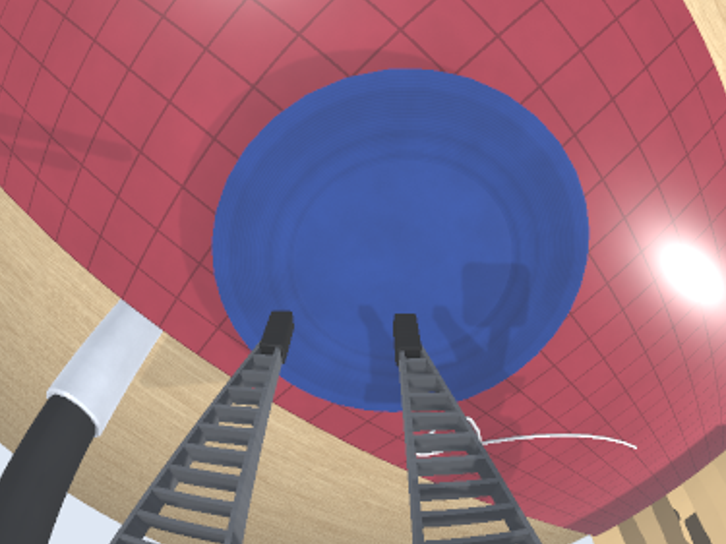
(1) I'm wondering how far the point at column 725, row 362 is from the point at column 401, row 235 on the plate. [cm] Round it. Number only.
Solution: 51
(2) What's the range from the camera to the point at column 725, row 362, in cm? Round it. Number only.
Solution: 33
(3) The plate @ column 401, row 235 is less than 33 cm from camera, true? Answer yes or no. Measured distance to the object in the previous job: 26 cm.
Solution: Yes
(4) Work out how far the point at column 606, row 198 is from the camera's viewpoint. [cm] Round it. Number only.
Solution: 23
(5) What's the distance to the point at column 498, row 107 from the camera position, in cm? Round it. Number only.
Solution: 19
